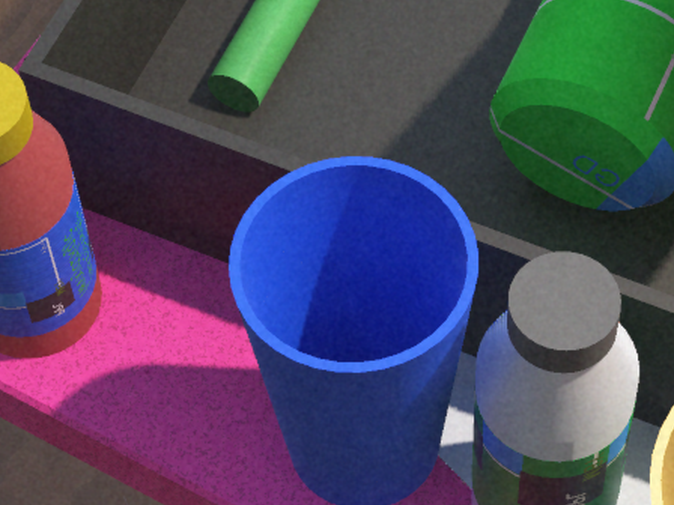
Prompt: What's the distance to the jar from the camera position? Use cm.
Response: 70.6

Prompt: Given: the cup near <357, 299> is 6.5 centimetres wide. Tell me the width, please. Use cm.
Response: 6.5

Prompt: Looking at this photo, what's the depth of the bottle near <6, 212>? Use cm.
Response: 65.2

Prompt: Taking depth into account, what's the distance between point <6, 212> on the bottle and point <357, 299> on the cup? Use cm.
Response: 10.9

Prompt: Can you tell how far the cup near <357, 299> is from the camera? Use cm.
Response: 68.2

